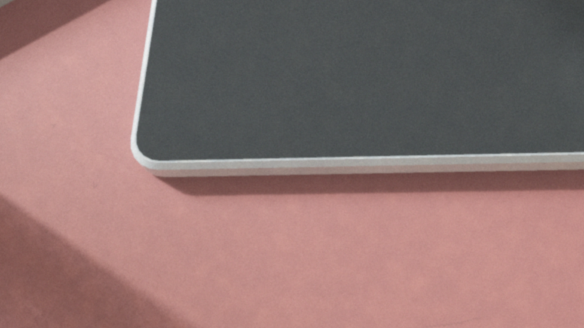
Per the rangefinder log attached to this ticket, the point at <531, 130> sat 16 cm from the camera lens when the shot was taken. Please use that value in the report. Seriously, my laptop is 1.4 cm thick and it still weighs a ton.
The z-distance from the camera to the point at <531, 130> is 16 cm.
